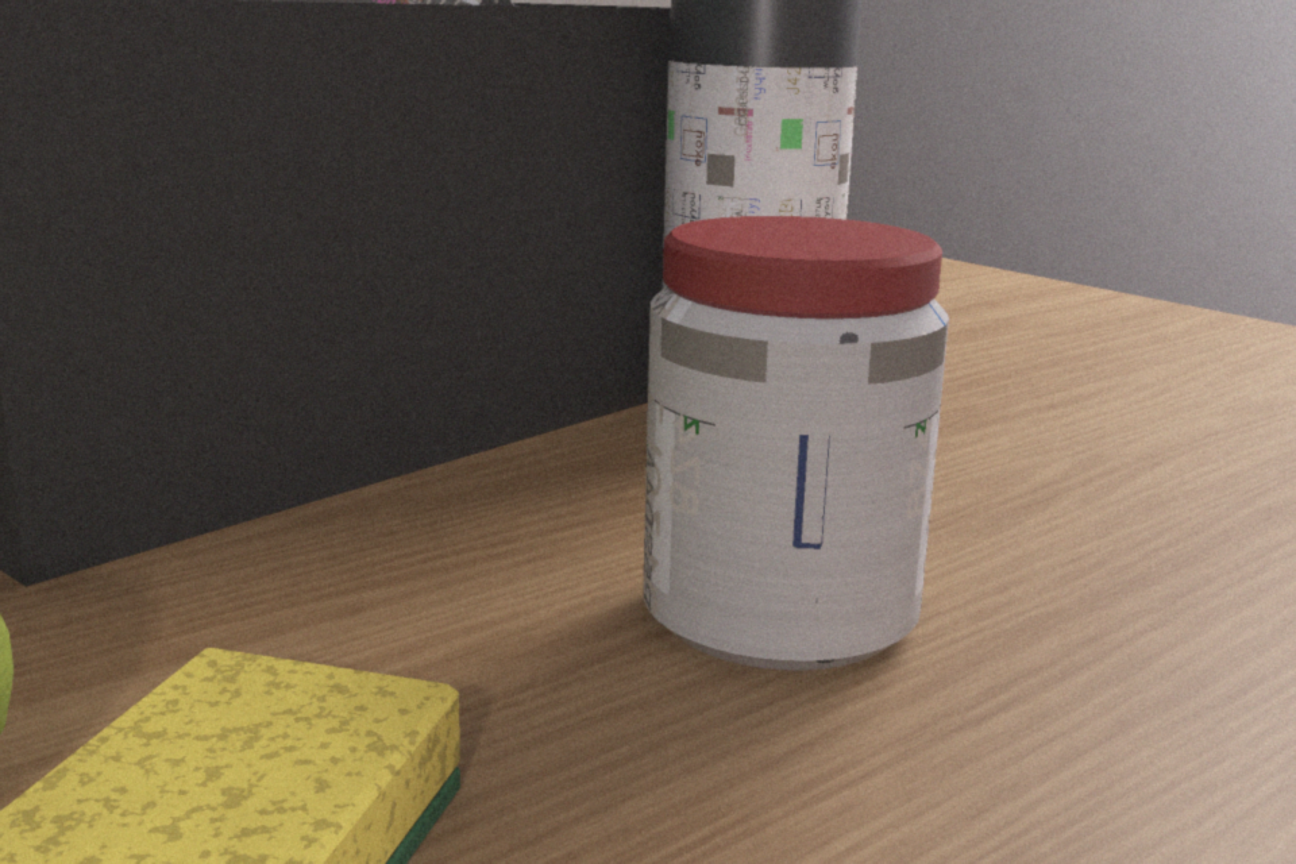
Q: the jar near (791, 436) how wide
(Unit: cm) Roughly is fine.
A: 8 cm
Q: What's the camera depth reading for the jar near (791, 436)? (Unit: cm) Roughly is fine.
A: 34 cm
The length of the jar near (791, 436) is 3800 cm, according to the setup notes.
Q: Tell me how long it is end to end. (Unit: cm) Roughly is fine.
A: I think there's been a mix-up: it looks like 13 cm, not 3800 cm.
